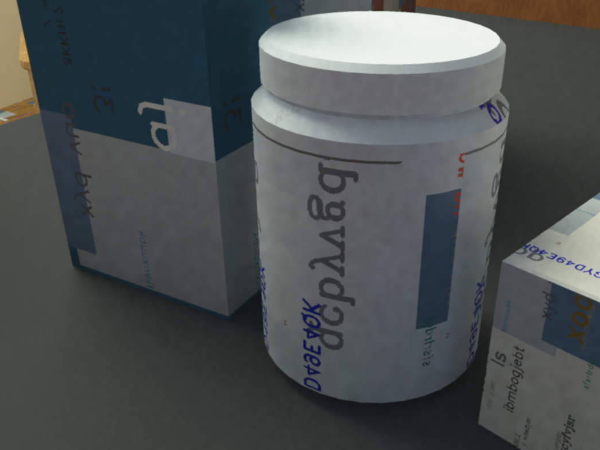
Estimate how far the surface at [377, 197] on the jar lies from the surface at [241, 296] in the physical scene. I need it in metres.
0.106 m
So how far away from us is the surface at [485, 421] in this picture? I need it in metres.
0.212 m
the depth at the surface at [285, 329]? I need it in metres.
0.221 m
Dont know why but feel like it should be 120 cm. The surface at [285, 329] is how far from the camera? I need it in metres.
0.221 m
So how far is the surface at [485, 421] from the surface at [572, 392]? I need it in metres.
0.037 m
